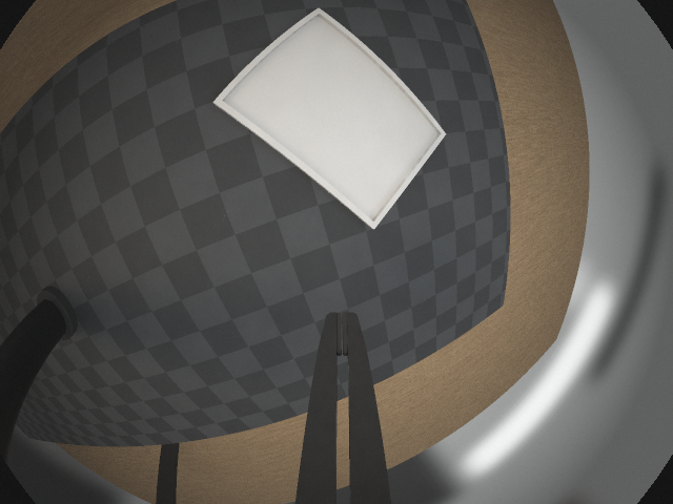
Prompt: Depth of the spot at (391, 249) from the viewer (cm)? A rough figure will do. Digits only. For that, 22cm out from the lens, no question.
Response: 22

